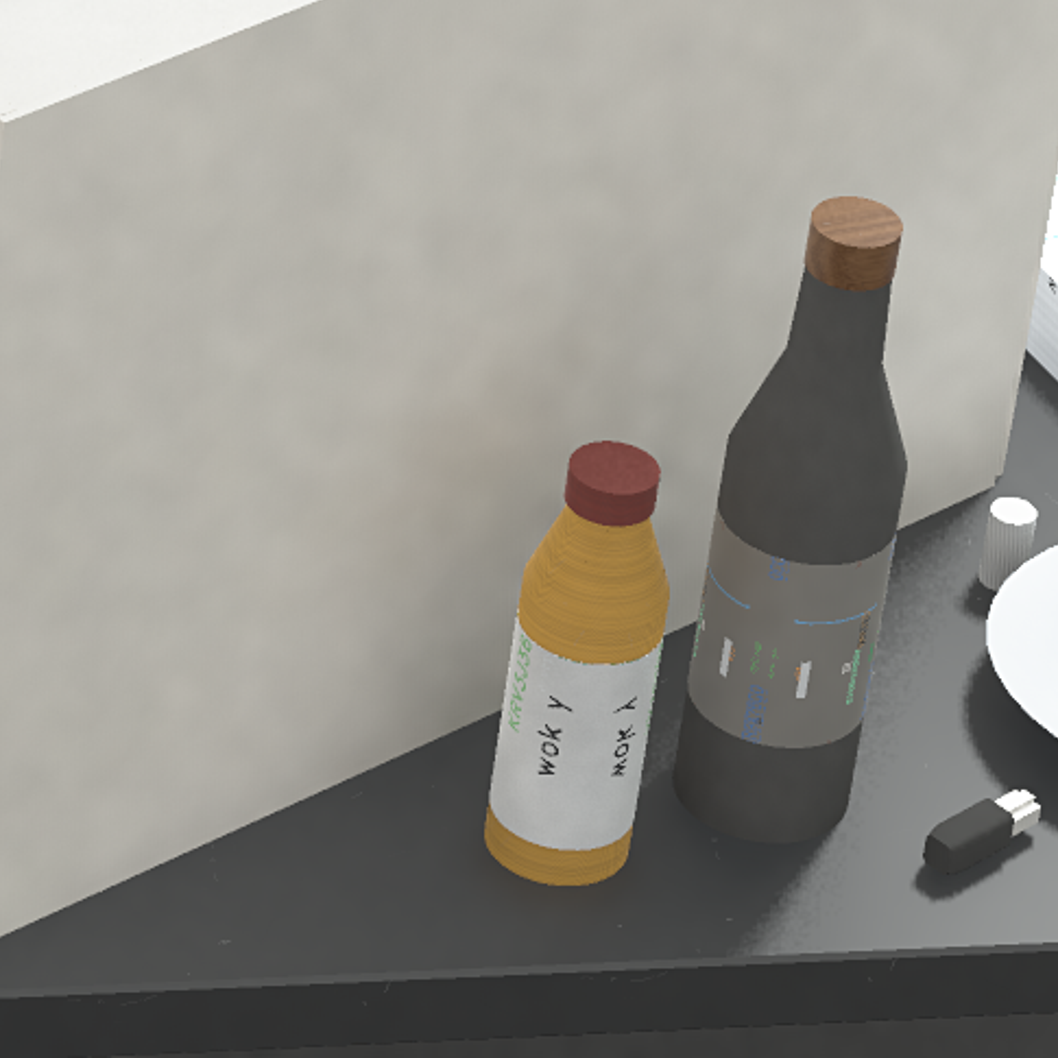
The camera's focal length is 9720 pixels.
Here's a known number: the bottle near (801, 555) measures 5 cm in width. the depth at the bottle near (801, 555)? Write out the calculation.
True span: about 5.0 cm (your figure)
Edges: (718, 503), (895, 534)
Span in the image = sqrt((895 - 718)^2 + (534 - 503)^2) = 180 px
Depth = focal length * true span / span in the image = 9720 * 5.0 / 180 = 270.0 cm
